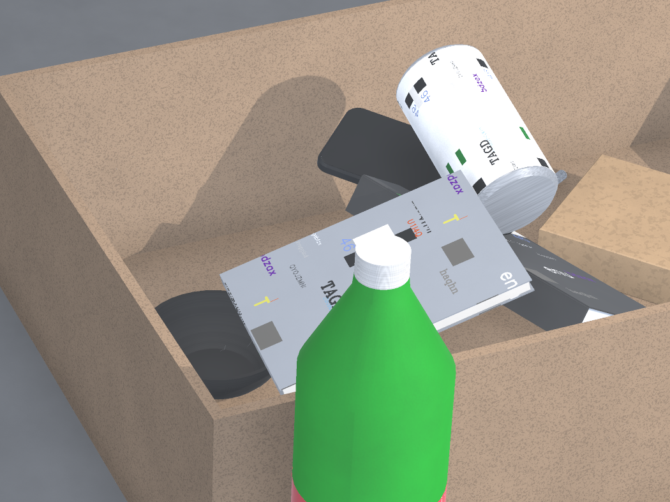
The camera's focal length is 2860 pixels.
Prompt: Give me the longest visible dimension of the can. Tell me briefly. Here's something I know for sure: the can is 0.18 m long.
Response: That's given as 0.18 m.

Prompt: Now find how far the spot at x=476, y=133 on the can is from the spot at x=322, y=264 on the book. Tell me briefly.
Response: I get 0.19 m.

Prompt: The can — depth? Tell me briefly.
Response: The depth is 2.54 m.

